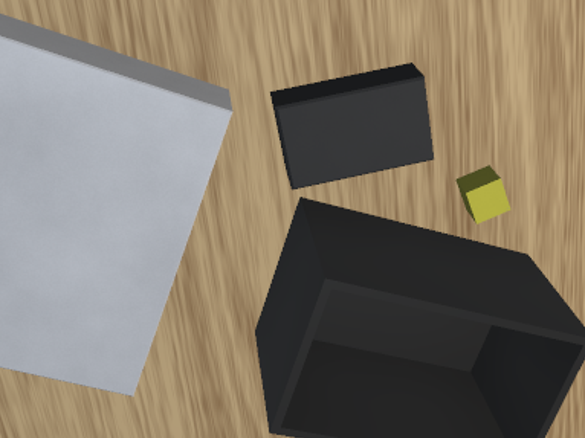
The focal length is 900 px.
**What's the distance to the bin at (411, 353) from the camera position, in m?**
approximately 0.464 m

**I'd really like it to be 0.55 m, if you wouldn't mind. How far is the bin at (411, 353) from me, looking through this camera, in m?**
approximately 0.464 m

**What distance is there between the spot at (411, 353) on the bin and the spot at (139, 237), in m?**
approximately 0.161 m

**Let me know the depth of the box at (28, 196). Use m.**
approximately 0.374 m

